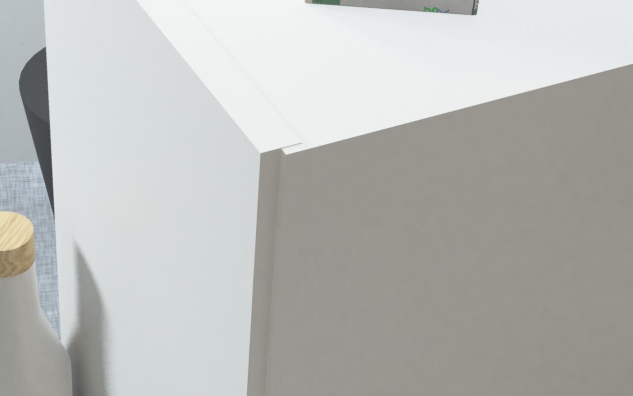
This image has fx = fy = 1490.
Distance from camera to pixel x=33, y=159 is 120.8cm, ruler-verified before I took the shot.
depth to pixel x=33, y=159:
120.8cm.
